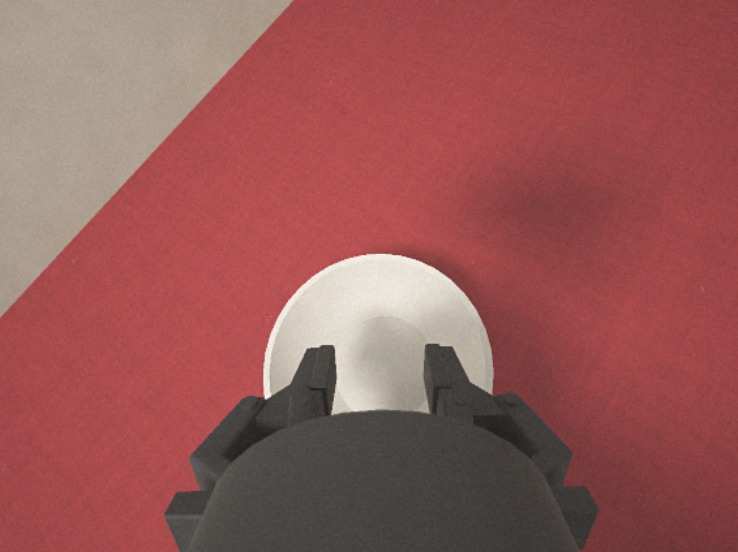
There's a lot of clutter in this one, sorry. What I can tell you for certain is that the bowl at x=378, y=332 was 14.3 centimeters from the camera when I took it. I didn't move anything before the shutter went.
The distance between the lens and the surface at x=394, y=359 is 13.8 centimeters.
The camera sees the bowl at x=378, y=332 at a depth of 14.3 centimeters.
